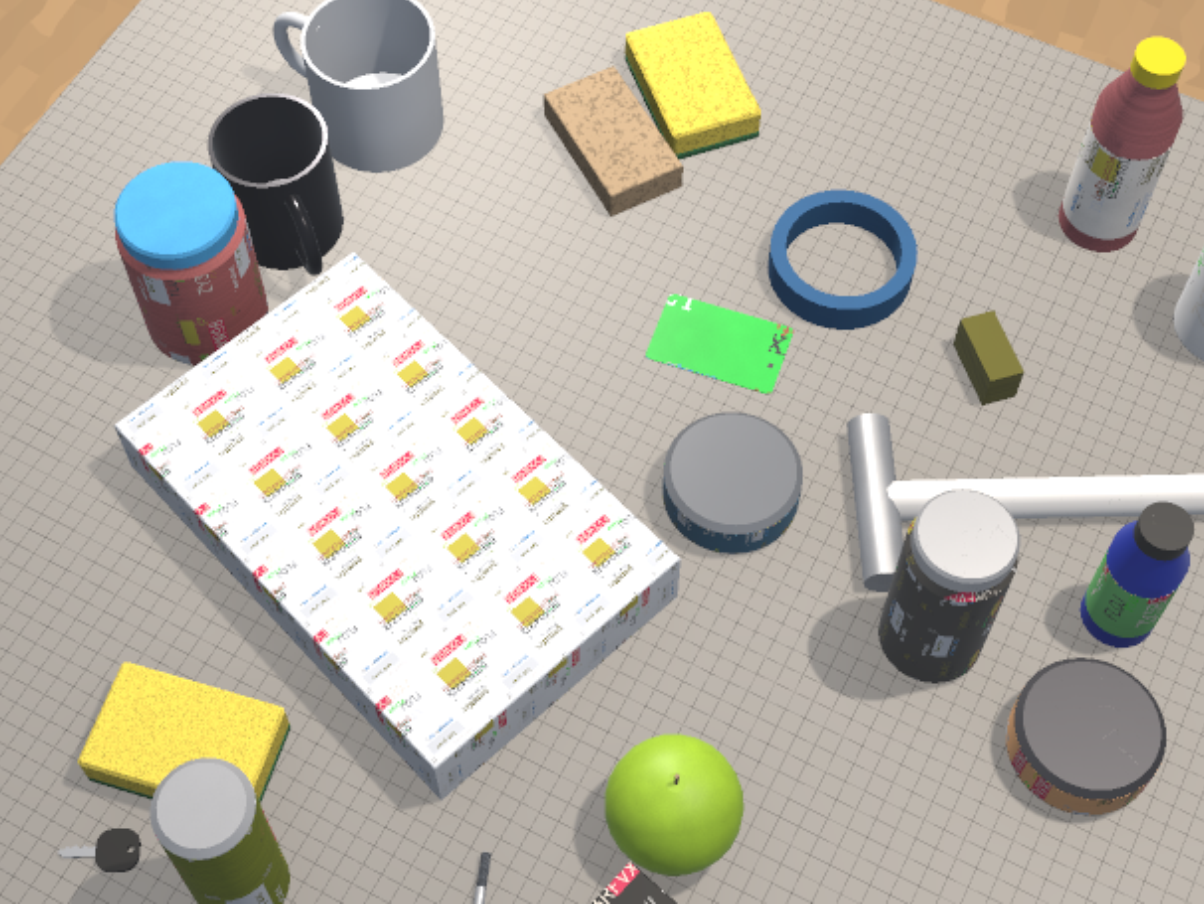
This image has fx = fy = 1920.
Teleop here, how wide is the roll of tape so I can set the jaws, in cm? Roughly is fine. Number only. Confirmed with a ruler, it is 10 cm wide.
10
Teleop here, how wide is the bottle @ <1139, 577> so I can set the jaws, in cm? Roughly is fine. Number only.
5
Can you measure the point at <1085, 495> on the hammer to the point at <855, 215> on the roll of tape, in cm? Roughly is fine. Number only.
27
